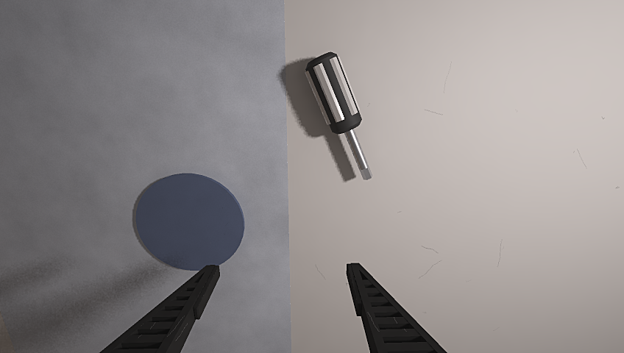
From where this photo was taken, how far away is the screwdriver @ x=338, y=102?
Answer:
About 19.1cm
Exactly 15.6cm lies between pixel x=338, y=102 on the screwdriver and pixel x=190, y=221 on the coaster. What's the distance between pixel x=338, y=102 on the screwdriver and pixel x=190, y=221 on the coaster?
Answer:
15.6cm
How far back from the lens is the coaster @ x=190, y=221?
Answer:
About 22.3cm
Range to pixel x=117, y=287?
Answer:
About 24.1cm
